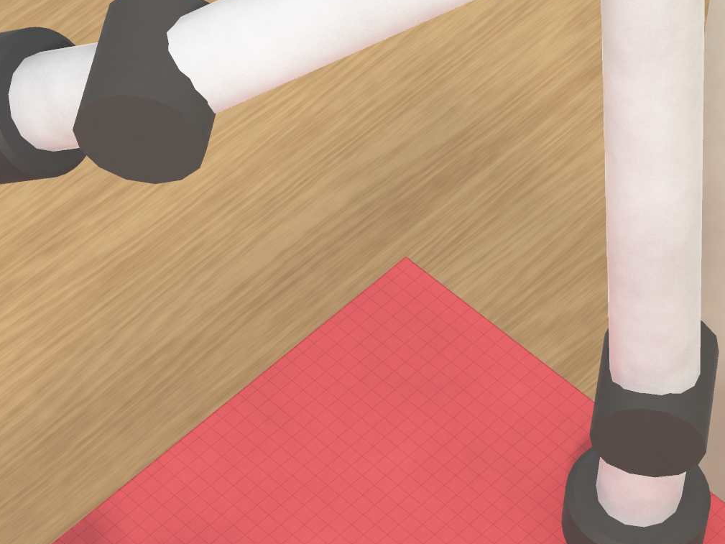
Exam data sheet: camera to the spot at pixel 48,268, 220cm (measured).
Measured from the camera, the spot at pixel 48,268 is 220cm away.
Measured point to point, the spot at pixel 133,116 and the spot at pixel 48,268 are 111cm apart.
